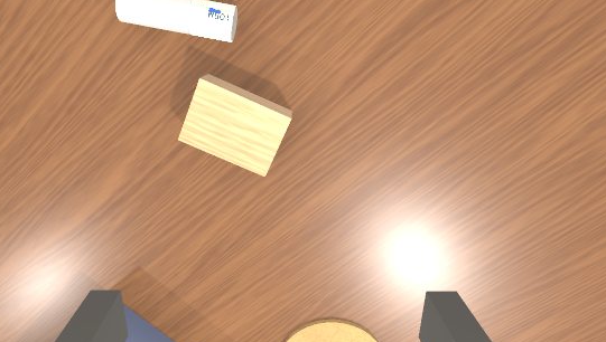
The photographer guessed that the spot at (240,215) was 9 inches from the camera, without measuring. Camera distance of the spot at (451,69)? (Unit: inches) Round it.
11 inches
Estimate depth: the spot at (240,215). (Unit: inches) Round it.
12 inches
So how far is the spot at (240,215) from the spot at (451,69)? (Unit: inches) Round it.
7 inches
